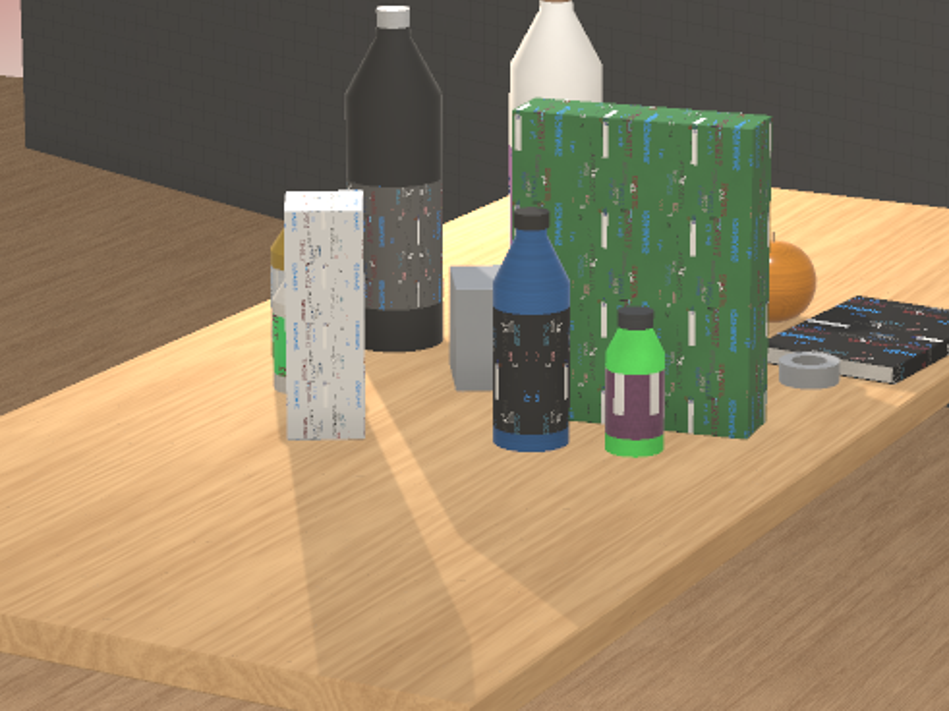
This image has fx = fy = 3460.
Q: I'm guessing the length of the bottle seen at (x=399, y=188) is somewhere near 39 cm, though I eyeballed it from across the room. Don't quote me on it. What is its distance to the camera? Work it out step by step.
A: Physical size ≈ 31.4 cm
Edge pixels: (394, 6), (394, 350)
Size in the image = 350 - 6 = 344 px
Distance = focal length · physical size / size in the image = 3460 · 31.4 / 344 = 315.8 cm
